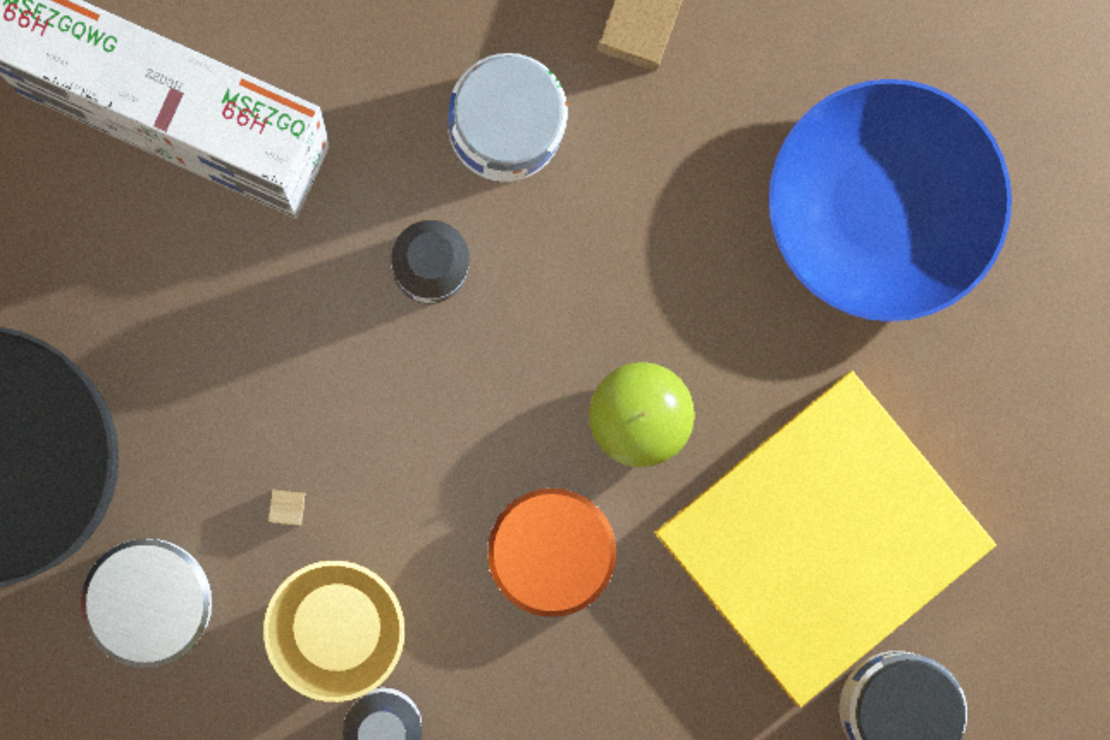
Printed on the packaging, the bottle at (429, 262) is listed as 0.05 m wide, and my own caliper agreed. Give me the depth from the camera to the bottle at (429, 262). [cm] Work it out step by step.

True size = 5.0 cm (your figure)
Edge pixels: (391, 262), (468, 262)
Apparent size = 468 − 391 = 77 px
Focal length ≈ 4400 px
Depth = focal length × true size ÷ apparent size = 4400 × 5.0 ÷ 77 = 285.7 cm
